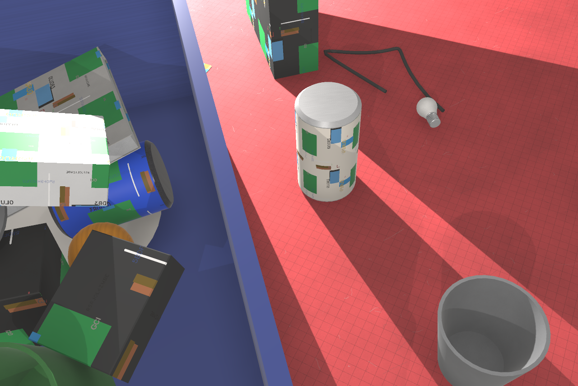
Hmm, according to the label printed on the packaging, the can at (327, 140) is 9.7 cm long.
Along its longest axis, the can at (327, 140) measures 9.7 cm.
